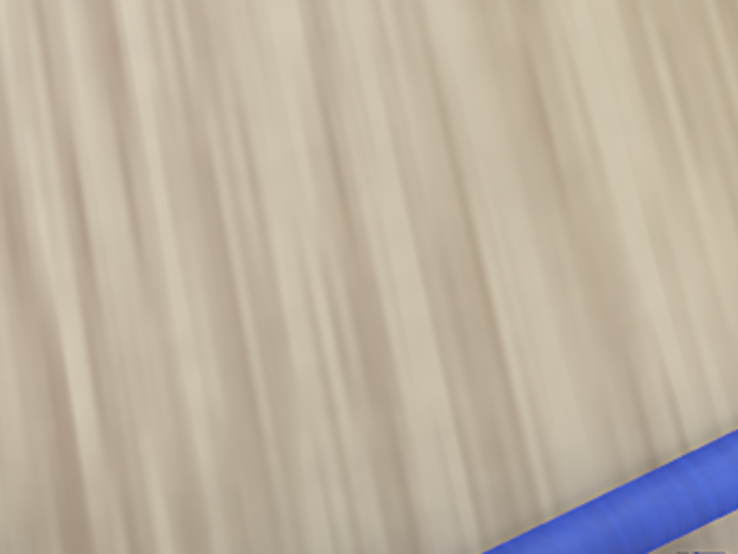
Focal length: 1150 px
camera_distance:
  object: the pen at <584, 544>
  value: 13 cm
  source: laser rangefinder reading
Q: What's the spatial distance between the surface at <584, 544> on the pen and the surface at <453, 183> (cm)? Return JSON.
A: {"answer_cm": 4.8}
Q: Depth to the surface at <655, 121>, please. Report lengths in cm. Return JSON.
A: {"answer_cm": 15.2}
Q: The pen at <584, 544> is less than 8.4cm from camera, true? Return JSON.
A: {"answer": false}
